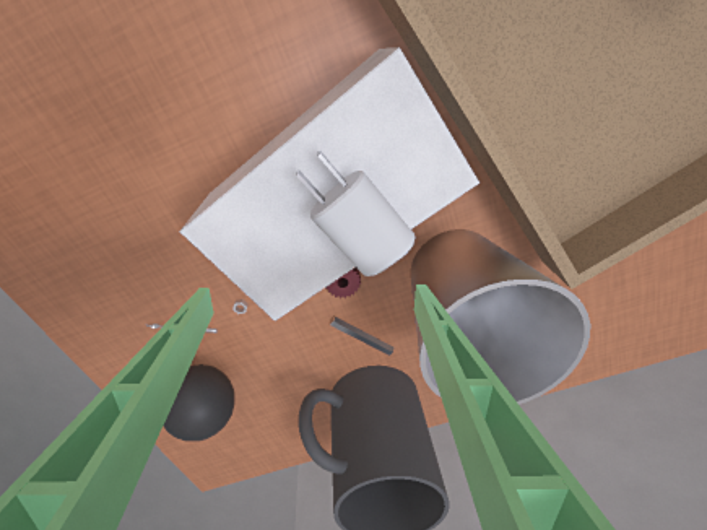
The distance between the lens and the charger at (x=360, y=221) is 0.171 metres.
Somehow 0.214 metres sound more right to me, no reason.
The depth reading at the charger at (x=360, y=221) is 0.171 metres.
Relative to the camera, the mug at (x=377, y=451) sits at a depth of 0.257 metres.
